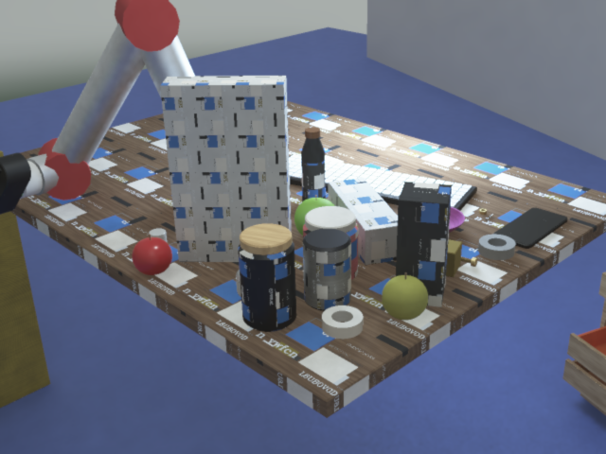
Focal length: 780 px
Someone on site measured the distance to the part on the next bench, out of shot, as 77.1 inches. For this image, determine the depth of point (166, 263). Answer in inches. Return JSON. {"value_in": 50.9}
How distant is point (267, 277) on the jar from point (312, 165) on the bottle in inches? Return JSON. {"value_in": 18}
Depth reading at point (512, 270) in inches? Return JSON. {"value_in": 51.2}
